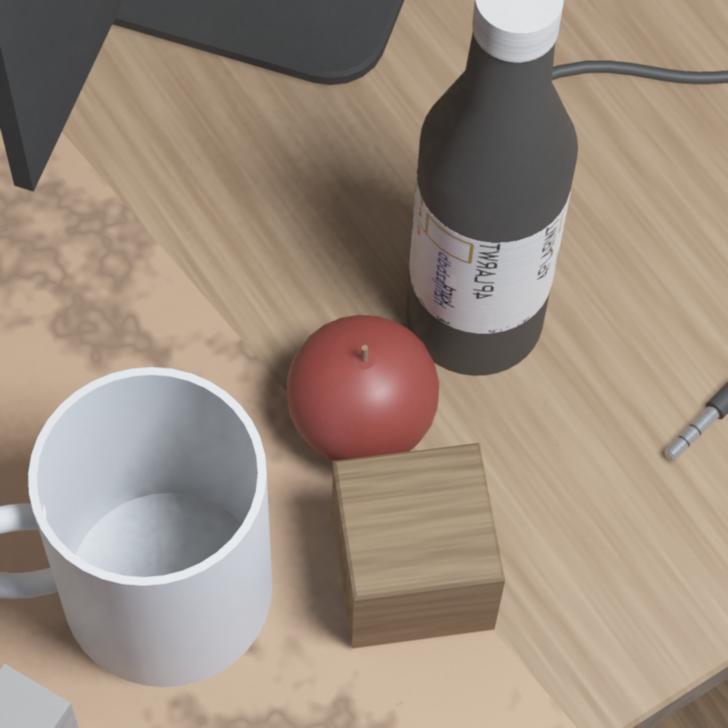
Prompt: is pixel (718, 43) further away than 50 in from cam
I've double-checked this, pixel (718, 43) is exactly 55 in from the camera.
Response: Yes

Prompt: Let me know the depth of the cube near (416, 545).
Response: 45 in

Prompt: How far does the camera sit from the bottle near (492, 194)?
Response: 44 in

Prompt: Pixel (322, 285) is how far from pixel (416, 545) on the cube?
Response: 9 in

